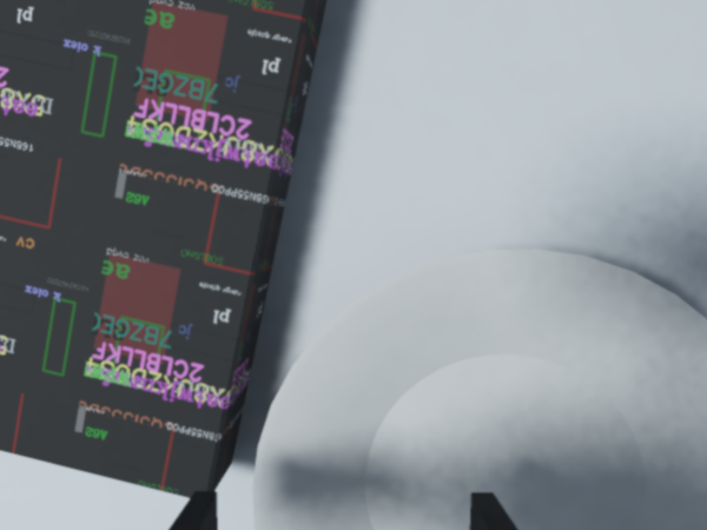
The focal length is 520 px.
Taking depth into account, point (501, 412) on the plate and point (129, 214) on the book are 14 cm apart.
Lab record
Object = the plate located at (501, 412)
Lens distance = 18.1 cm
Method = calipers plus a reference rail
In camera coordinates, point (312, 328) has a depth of 18.6 cm.
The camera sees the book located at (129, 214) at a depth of 15.9 cm.
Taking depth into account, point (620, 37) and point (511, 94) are 3.9 cm apart.
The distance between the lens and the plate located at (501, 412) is 18.1 cm.
